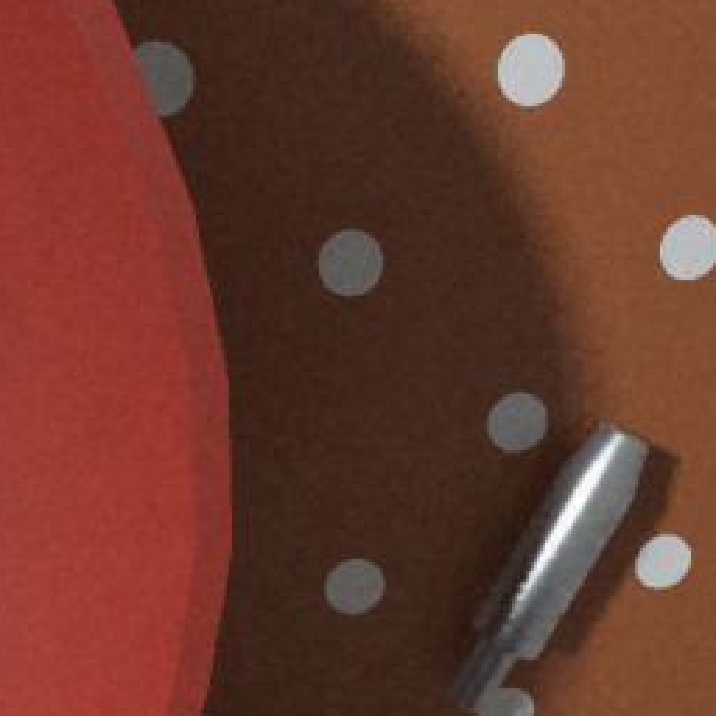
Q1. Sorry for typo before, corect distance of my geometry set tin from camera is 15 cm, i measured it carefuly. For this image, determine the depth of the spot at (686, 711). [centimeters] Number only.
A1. 15.6

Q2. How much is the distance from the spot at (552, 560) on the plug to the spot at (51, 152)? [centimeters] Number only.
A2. 7.9

